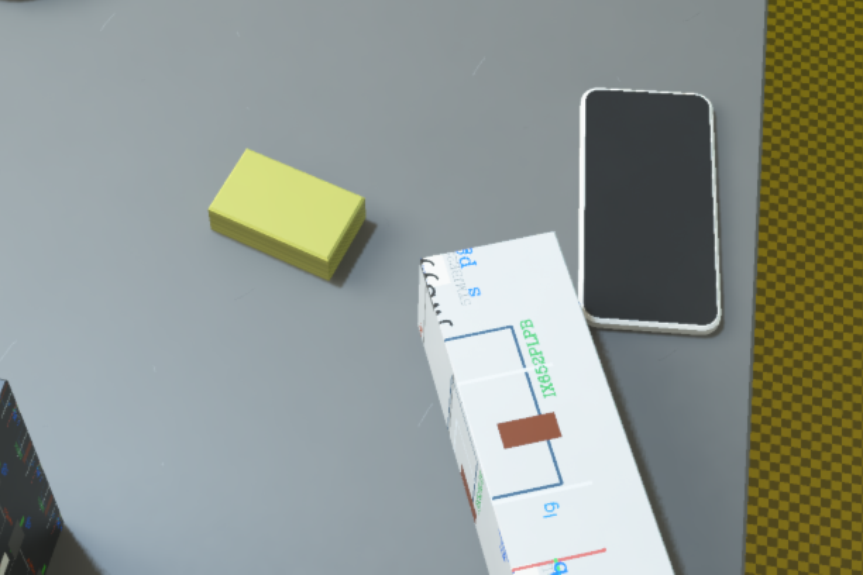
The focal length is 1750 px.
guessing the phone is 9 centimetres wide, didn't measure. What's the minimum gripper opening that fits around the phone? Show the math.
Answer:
Depth: about 91.9 cm
Opposite edges: (580, 212), (717, 212)
Span in the image = 717 - 580 = 137 px
Actual span = depth * span in the image / focal length = 91.9 * 137 / 1750 = 7.2 cm
